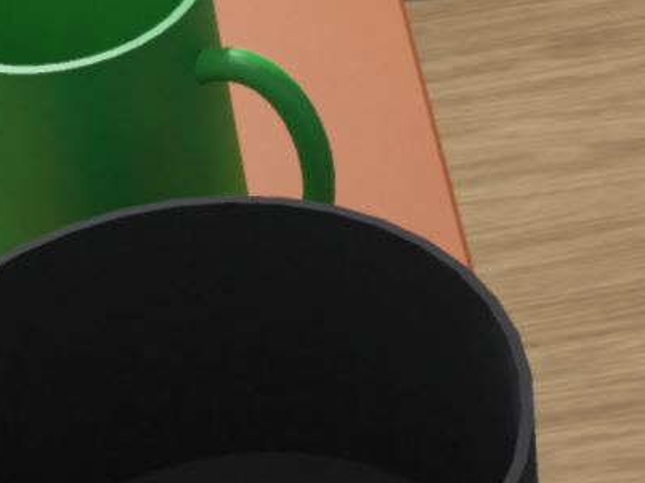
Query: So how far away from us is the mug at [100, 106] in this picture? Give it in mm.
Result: 685
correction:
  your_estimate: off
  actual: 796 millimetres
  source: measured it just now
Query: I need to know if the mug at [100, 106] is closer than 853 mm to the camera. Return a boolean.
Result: true
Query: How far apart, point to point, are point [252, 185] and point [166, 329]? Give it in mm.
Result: 163
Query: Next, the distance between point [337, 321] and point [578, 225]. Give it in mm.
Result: 1766
